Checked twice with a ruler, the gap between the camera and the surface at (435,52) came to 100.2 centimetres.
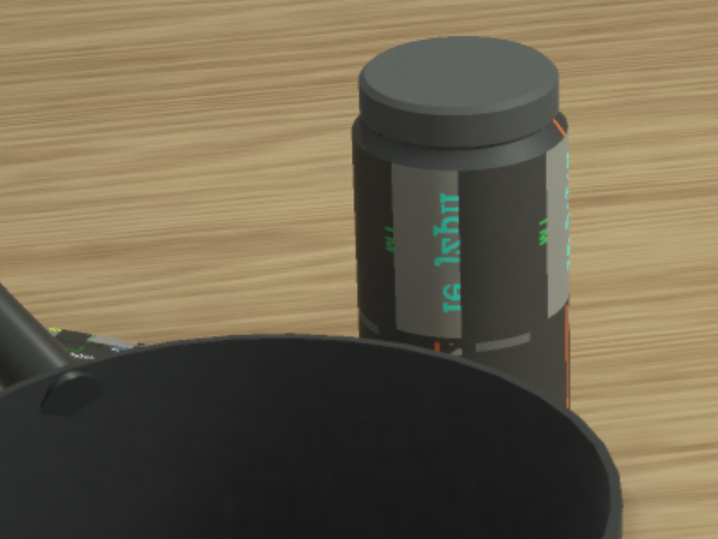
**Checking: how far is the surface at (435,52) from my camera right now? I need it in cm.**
100.2 centimetres.

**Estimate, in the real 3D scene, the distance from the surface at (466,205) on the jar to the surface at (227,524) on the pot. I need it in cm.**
Around 12.1 centimetres.

